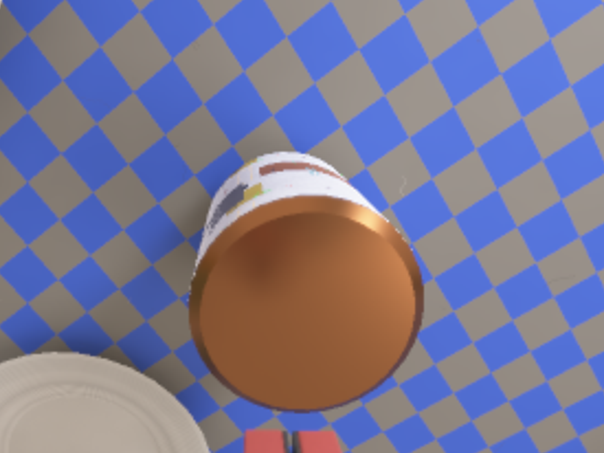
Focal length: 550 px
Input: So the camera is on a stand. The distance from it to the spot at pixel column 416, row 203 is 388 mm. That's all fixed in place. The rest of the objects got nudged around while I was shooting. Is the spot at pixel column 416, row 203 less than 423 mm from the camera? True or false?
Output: True
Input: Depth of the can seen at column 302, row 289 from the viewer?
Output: The depth is 231 mm.
